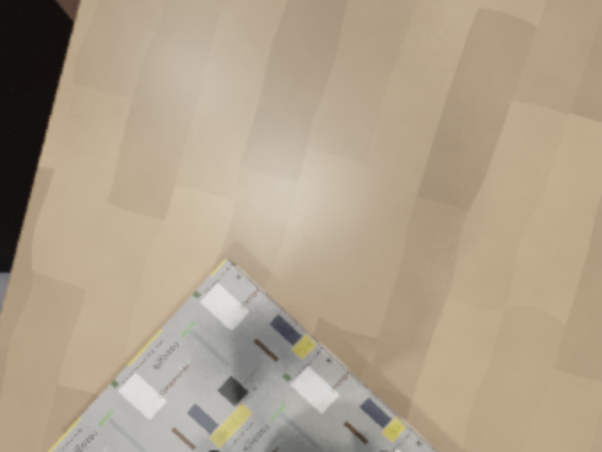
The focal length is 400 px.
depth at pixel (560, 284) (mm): 210
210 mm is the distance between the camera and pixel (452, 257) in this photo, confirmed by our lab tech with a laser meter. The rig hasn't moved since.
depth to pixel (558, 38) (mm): 224
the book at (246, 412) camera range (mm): 173
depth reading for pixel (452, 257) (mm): 210
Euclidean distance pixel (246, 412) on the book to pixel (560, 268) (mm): 171
